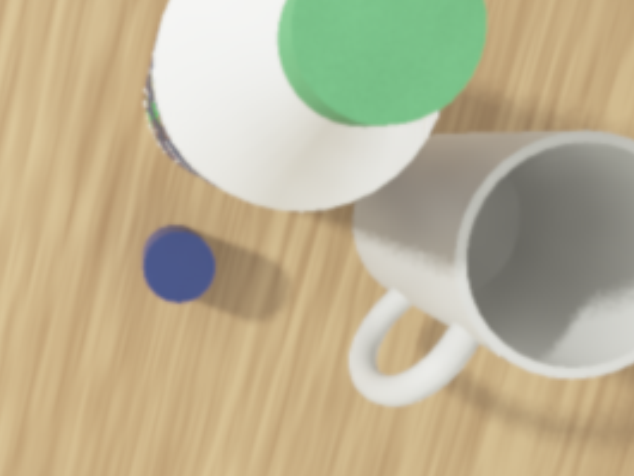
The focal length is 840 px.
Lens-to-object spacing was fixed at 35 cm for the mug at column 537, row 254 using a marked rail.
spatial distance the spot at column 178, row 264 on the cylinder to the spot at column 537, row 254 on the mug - 14 cm
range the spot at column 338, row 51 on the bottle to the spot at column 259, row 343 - 23.6 cm
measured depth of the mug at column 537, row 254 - 35 cm
